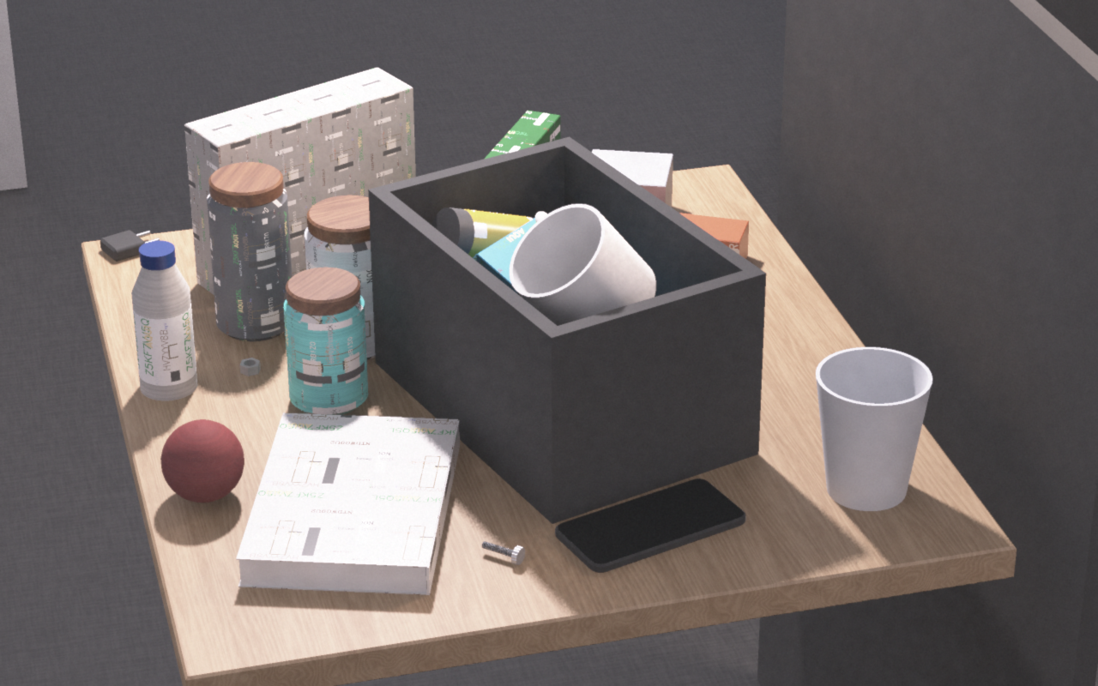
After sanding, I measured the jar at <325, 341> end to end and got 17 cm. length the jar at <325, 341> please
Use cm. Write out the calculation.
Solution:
Physical size ≈ 17.0 cm, as given
Answer: 17.0 cm
